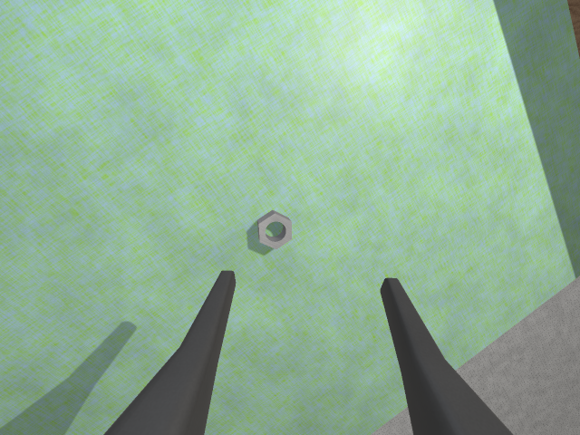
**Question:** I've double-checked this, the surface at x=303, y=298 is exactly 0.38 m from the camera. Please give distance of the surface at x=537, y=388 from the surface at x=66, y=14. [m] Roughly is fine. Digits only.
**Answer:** 3.4

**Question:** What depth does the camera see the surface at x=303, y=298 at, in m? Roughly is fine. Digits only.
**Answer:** 0.38

